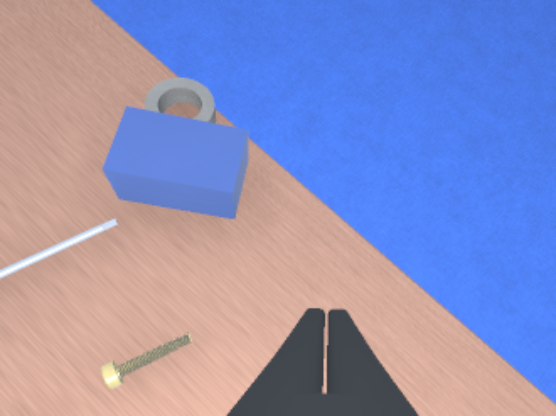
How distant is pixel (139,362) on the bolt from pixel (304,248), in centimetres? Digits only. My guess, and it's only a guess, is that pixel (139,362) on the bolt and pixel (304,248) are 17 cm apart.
13.1
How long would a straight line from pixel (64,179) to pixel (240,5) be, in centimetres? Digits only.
106.9
